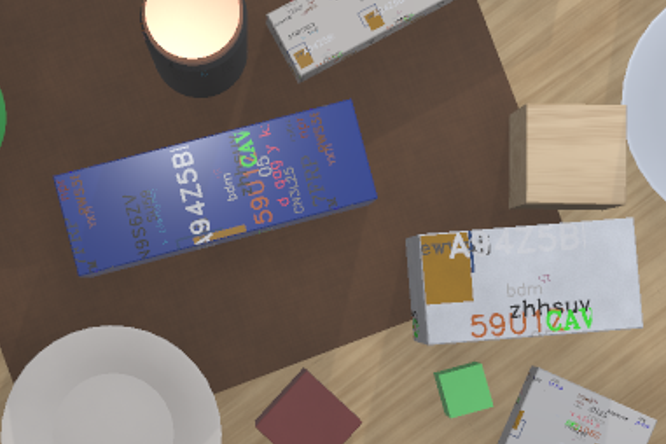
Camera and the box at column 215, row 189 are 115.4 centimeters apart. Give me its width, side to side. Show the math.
Distance = 115.4 cm (your figure)
Edge pixels: (202, 139), (228, 240)
Size in the image = sqrt((228 - 202)^2 + (240 - 139)^2) = 104 px
Focal length: about 1510 px
Physical size = distance * size in the image / focal length = 115.4 * 104 / 1510 = 7.9 cm
